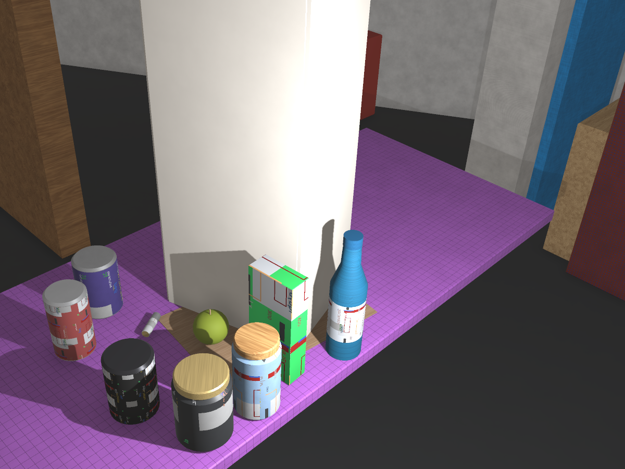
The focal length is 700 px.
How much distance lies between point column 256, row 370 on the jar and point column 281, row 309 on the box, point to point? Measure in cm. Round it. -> 10 centimetres
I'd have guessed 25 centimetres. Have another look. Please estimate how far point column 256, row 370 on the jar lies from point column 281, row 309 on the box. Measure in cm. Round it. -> 10 centimetres
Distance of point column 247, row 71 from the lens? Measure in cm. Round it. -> 94 centimetres
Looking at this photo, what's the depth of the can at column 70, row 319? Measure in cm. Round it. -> 108 centimetres
